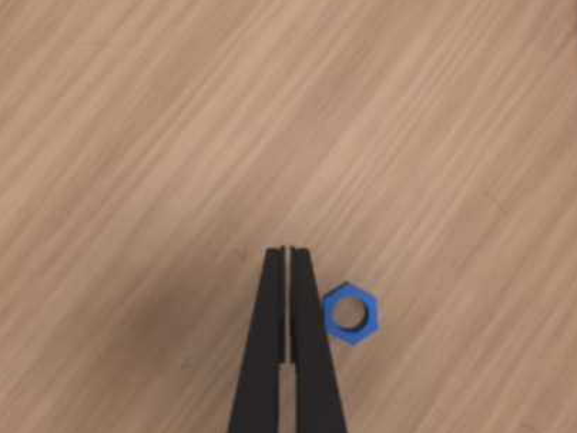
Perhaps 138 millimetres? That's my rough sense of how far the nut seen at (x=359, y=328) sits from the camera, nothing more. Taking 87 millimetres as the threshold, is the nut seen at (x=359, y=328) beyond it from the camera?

Yes

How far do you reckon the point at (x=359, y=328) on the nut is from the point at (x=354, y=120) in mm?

53

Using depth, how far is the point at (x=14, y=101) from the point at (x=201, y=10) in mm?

55

